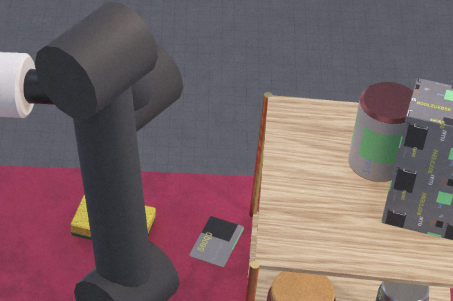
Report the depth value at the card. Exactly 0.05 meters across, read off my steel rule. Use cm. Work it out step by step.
Physical span ≈ 5.0 cm (as stated)
Edge pixels: (201, 233), (232, 249)
Apparent span = √((232 − 201)² + (249 − 233)²) = 35 px
Focal length ≈ 1360 px
Depth = focal length × physical span / apparent span = 1360 × 5.0 / 35 = 194.3 cm
